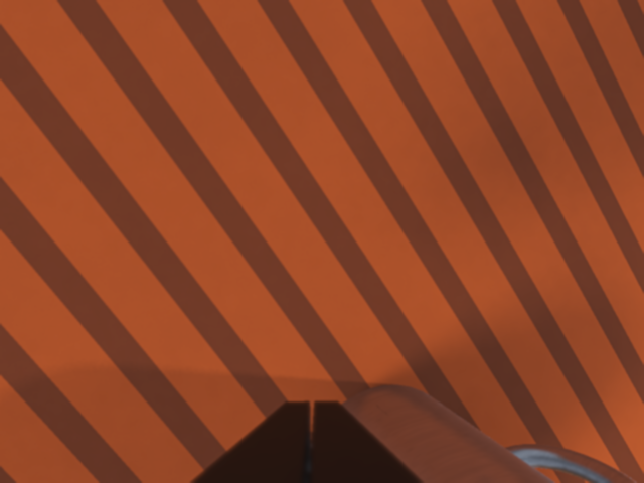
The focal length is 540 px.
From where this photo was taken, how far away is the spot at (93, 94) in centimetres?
20 cm
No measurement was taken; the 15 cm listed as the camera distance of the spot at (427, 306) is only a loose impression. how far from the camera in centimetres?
24.9 cm
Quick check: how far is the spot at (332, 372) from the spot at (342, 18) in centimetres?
15.2 cm
